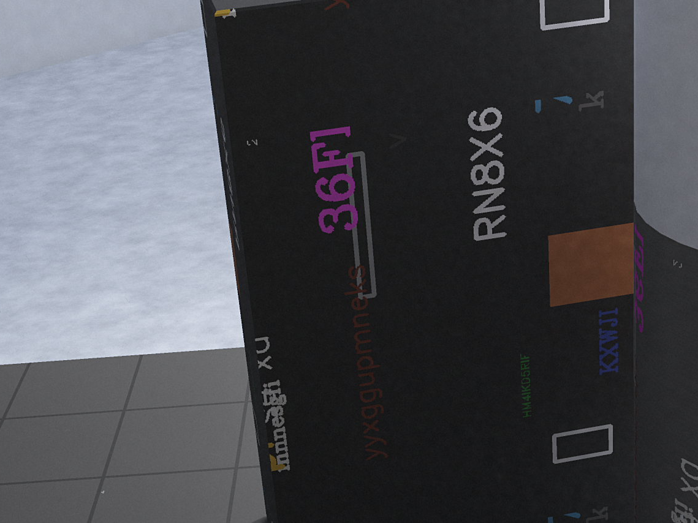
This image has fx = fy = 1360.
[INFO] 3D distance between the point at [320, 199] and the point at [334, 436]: 8.1 centimeters.
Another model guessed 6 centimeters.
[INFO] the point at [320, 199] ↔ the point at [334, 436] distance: 8.1 centimeters.
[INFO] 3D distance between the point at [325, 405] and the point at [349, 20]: 12.3 centimeters.
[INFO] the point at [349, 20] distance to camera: 38.4 centimeters.
